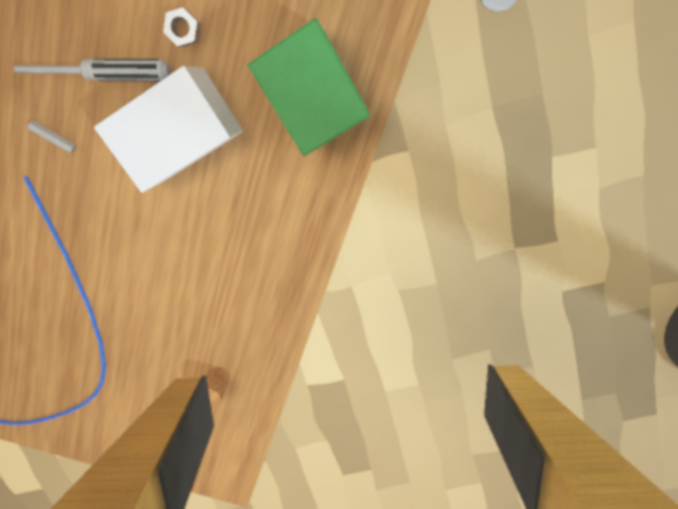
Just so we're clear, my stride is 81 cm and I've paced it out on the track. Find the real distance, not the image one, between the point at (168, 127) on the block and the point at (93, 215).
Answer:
I'd say 11.1 cm.
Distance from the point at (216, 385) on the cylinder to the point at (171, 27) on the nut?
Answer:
~26 cm
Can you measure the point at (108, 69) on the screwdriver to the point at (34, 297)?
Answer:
About 19.7 cm apart.
